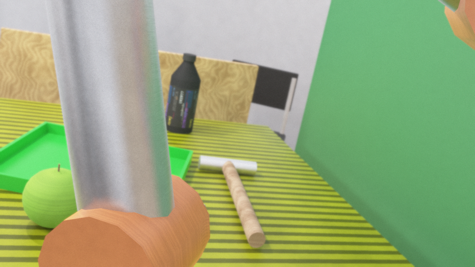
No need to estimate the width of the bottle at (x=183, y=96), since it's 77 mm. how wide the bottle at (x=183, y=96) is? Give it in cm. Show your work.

Physical span ≈ 7.7 cm (your figure)
So the width is 7.7 cm.
